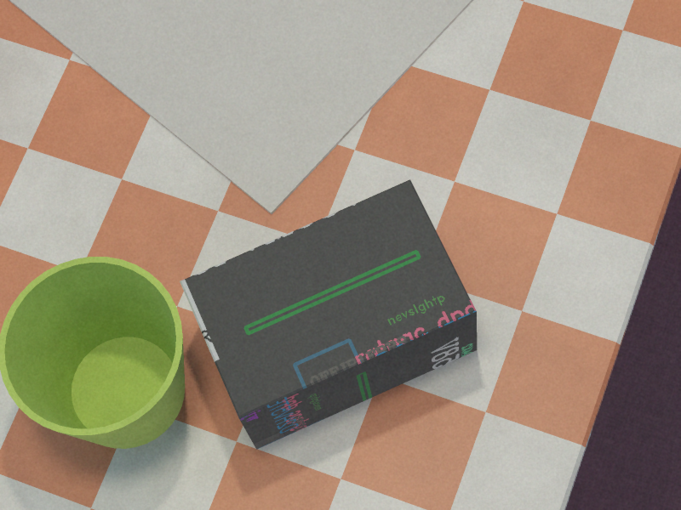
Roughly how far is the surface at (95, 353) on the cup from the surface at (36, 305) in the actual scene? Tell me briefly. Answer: I get 2.6 inches.
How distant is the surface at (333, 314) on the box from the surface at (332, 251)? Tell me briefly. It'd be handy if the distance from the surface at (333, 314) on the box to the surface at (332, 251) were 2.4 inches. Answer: Straight line: 1.2 inches.
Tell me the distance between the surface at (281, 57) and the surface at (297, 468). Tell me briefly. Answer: 8.7 inches or so.
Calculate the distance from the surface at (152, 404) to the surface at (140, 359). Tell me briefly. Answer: About 3.5 inches.
